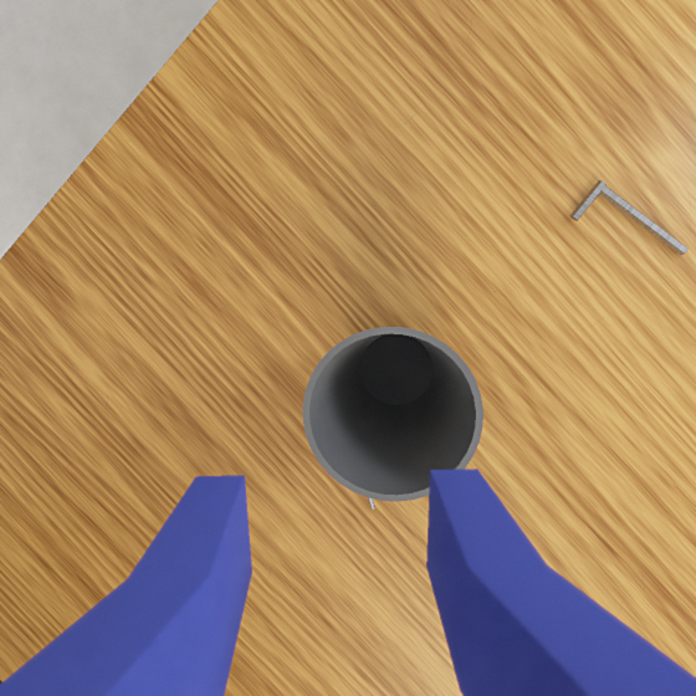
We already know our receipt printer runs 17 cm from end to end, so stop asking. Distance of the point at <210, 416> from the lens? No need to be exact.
around 33 cm
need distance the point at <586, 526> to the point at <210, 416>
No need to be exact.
around 26 cm
